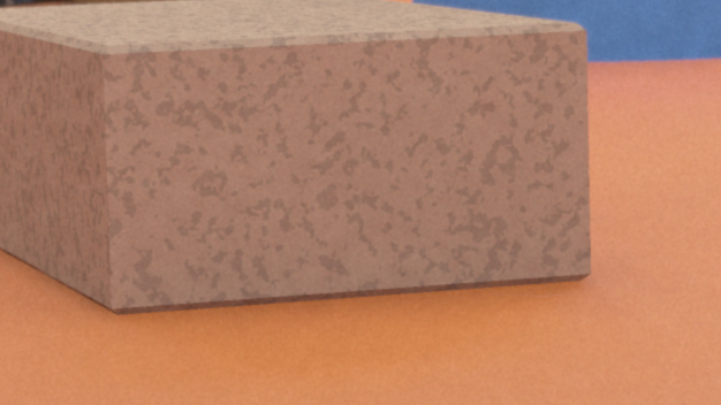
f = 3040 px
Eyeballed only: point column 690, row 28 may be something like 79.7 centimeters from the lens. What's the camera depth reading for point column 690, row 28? Around 62.2 centimeters
